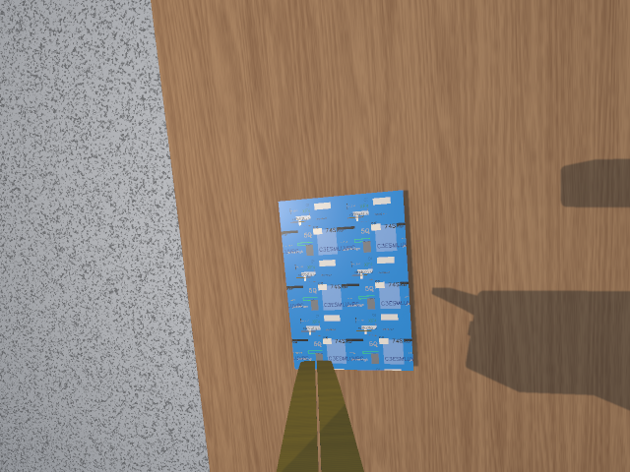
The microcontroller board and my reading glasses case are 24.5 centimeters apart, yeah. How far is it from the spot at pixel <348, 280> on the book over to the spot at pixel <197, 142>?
That's roughly 20.9 centimeters.
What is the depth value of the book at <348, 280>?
About 30.3 centimeters from the camera.
